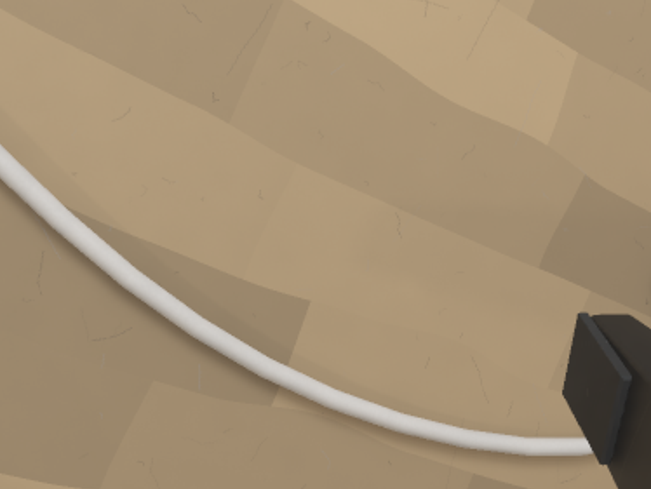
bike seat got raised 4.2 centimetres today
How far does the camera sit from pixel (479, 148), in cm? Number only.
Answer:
21.4
